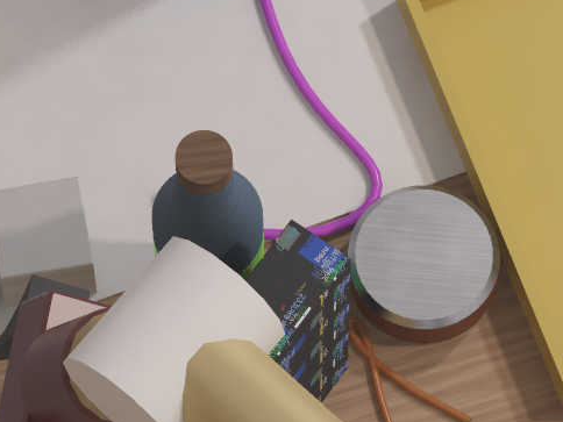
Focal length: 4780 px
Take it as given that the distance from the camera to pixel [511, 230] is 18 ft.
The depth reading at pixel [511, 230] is 18 ft.
